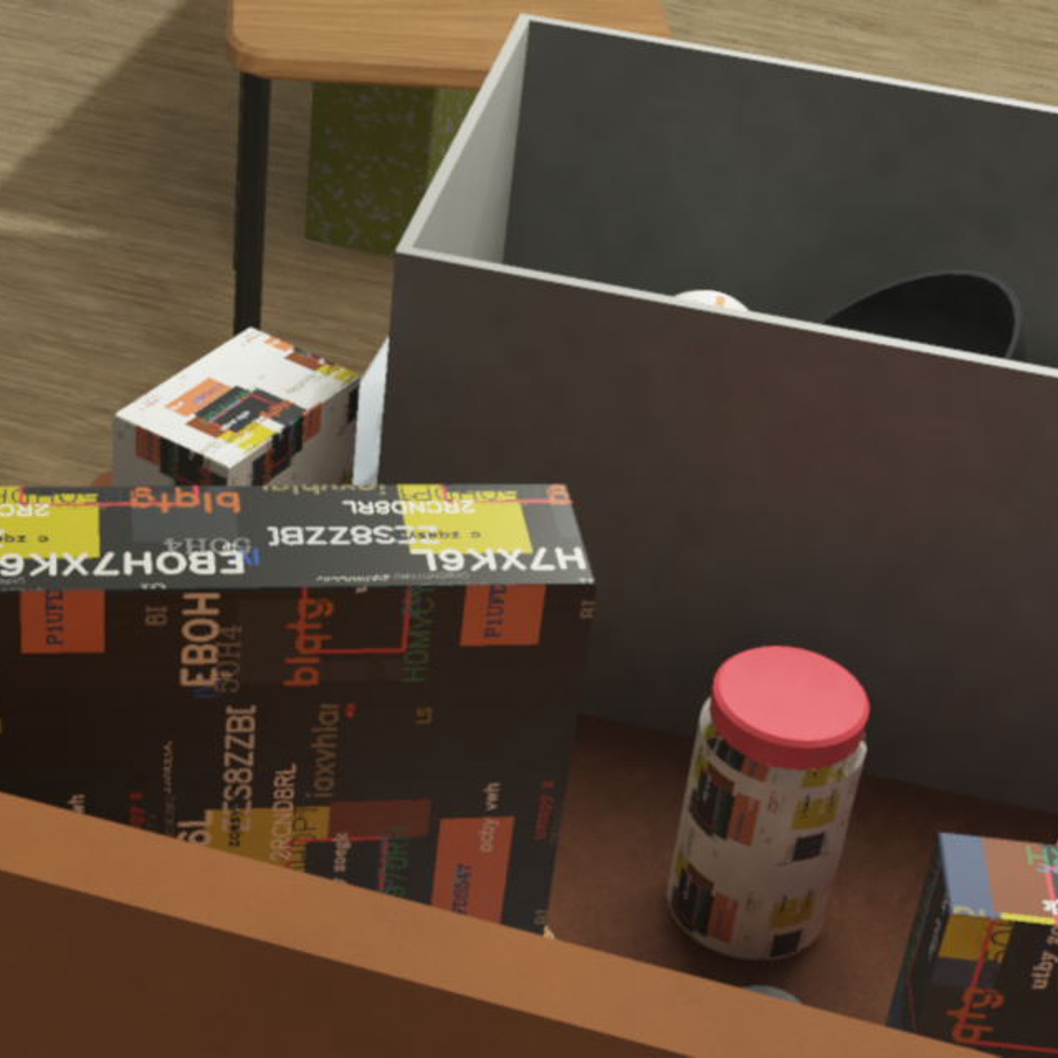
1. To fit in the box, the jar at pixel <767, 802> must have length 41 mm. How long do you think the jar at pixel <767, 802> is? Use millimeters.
Roughly 129 millimeters.
